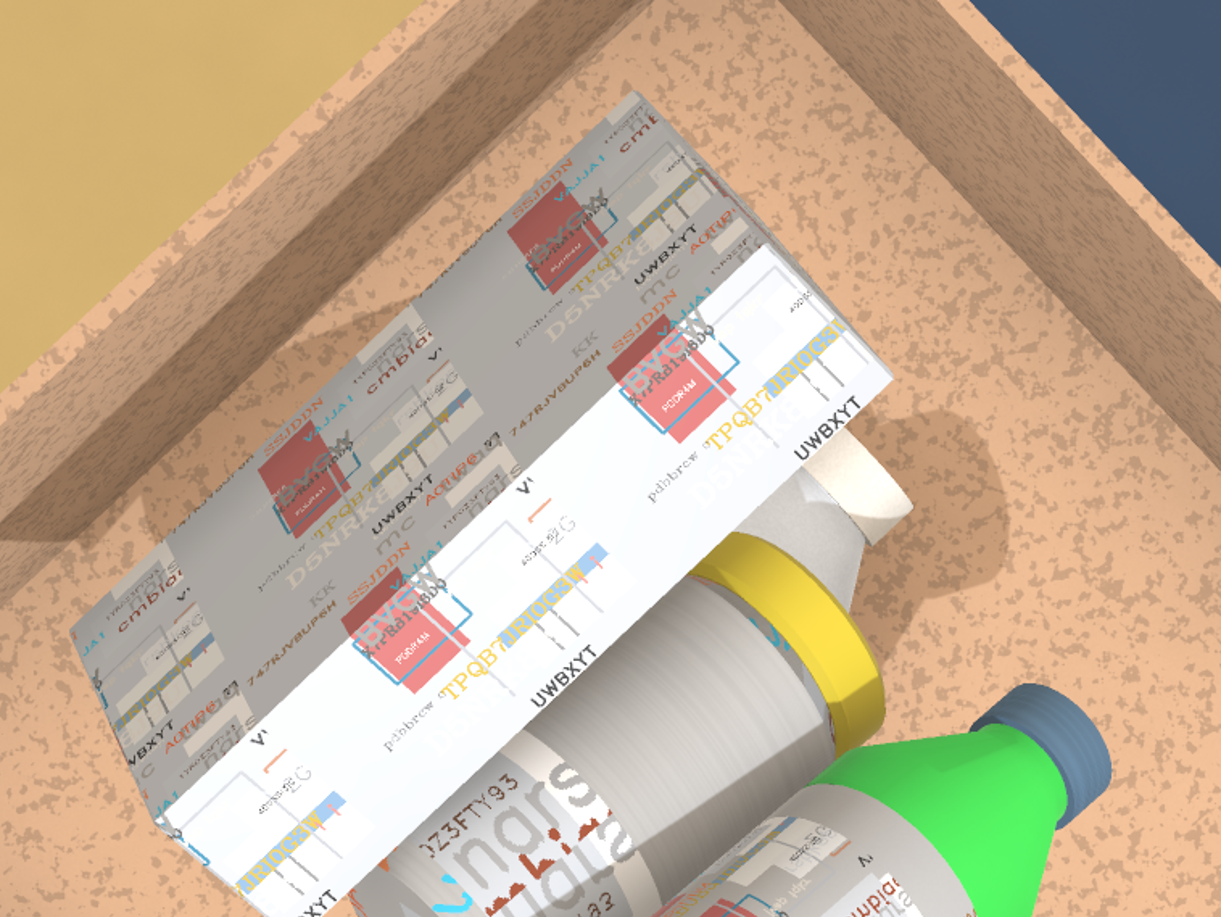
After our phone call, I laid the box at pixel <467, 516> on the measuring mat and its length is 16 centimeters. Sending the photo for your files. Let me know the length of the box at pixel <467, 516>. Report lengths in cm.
16 centimeters.

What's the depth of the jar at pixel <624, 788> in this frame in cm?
94 centimeters.

